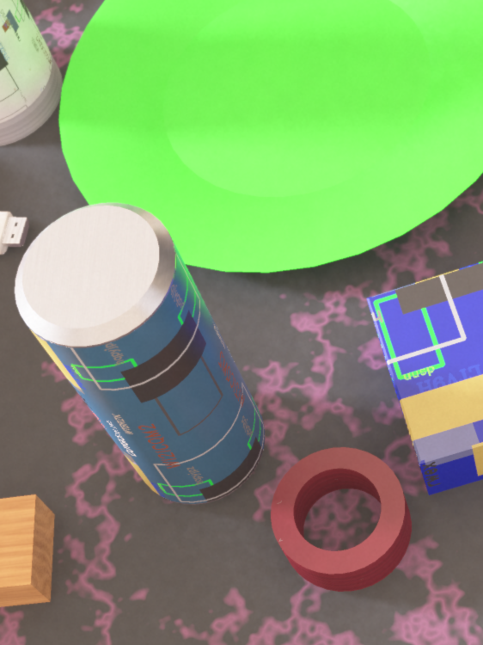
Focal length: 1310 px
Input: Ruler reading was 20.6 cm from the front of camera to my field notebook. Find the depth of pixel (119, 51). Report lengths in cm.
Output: Approx. 62 cm
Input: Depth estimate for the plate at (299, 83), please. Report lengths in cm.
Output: Approx. 59.4 cm
